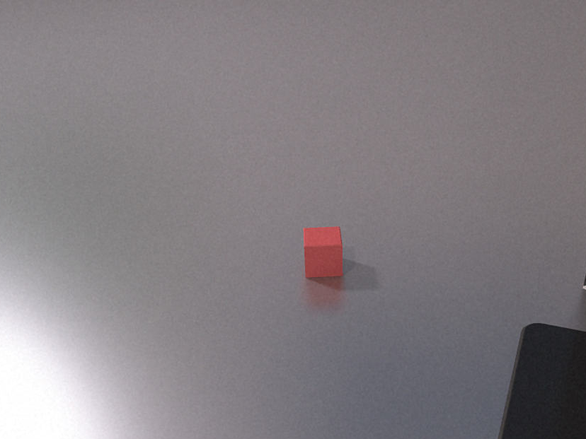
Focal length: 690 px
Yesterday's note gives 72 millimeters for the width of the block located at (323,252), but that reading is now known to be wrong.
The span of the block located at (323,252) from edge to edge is 24 millimeters.
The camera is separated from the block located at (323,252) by 443 millimeters.
